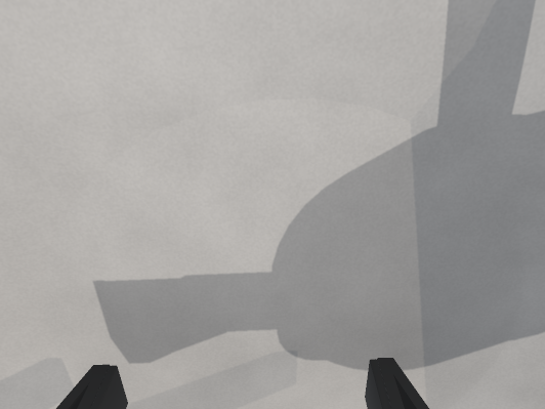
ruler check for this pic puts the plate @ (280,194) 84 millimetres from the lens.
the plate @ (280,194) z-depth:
84 millimetres
